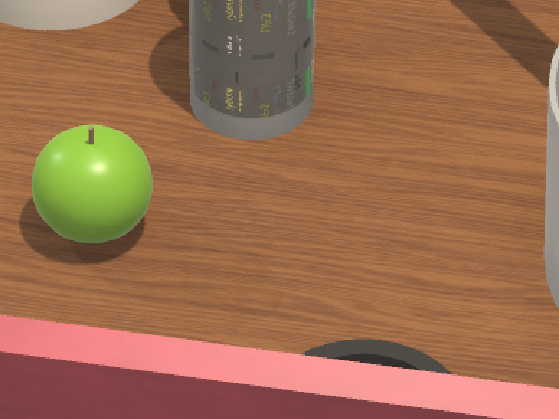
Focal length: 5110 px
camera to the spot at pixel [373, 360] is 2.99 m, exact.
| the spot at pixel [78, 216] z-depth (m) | 3.1 |
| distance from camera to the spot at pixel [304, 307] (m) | 3.1 |
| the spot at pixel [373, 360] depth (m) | 2.99 |
